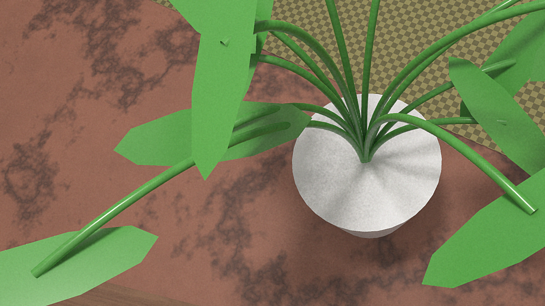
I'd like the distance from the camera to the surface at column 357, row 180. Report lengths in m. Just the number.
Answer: 0.373
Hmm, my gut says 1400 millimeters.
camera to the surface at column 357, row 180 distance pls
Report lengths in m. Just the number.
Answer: 0.373
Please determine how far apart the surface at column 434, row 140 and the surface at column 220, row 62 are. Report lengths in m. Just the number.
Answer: 0.238
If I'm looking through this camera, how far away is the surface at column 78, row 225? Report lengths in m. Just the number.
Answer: 0.511
